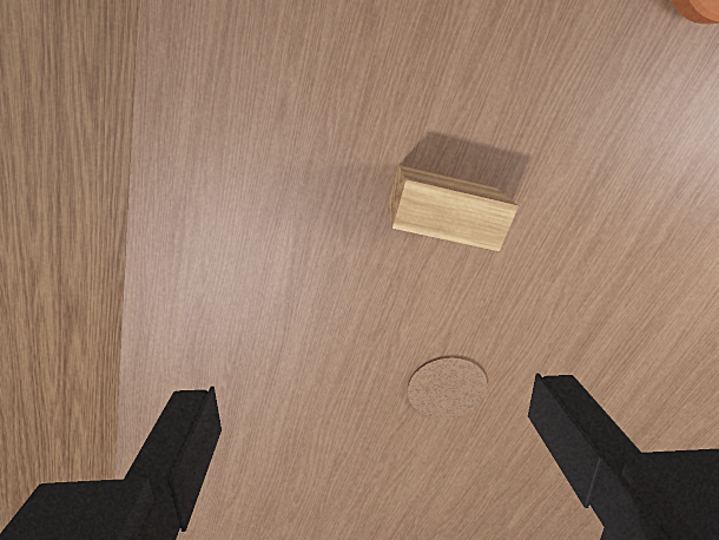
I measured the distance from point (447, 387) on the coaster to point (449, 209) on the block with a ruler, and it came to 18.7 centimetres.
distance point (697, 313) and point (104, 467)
137 centimetres
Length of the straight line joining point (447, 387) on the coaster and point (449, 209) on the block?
18.7 centimetres
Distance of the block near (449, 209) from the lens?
24.3 centimetres
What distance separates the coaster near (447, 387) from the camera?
36 centimetres
